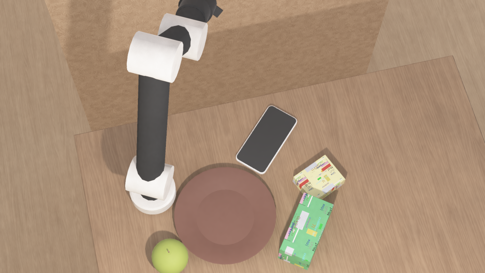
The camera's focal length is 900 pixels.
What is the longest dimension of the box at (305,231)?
0.14 m, roughly.
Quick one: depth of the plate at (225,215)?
Around 1.87 m.
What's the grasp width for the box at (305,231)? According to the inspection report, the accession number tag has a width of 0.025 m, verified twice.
Probably around 0.07 m.
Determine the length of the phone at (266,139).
About 0.15 m, I think.
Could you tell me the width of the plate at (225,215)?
I'd put it at 0.21 m.
